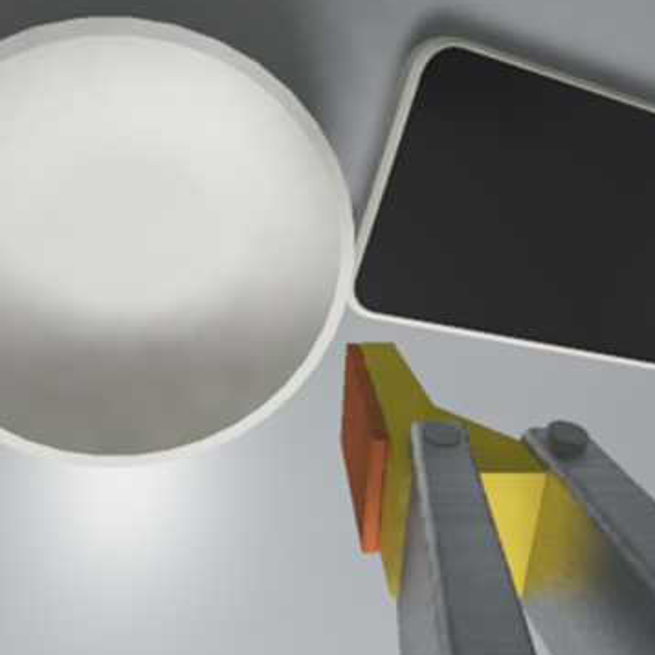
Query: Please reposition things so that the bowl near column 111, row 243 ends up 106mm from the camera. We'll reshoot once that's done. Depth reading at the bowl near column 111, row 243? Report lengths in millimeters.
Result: 141
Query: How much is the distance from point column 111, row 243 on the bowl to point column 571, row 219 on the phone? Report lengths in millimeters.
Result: 121
